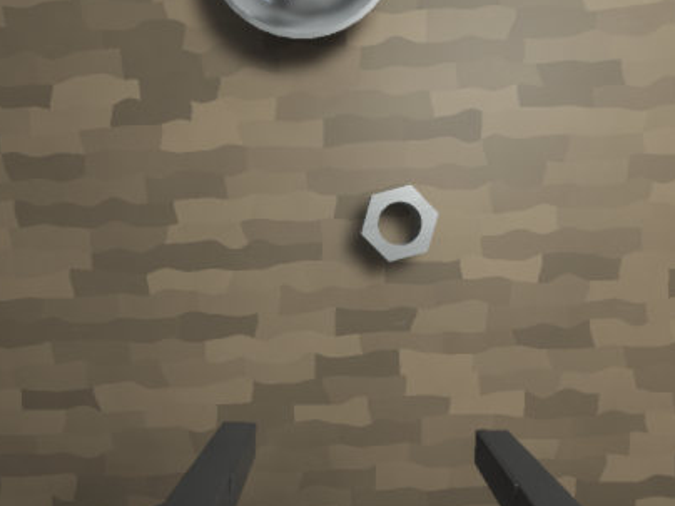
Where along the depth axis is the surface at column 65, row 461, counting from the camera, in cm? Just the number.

26.9

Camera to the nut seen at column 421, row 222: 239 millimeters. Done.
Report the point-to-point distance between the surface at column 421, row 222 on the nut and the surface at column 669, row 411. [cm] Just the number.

20.1

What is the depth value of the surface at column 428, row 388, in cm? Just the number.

26.6

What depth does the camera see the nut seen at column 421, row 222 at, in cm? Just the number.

23.9

